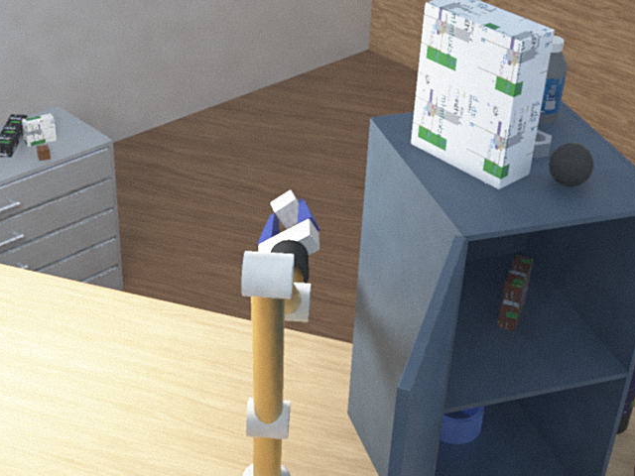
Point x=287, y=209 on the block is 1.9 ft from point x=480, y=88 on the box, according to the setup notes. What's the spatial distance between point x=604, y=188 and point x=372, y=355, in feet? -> 1.6
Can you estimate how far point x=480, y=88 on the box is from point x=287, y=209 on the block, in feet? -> 1.9
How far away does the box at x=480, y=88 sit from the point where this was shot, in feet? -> 4.5
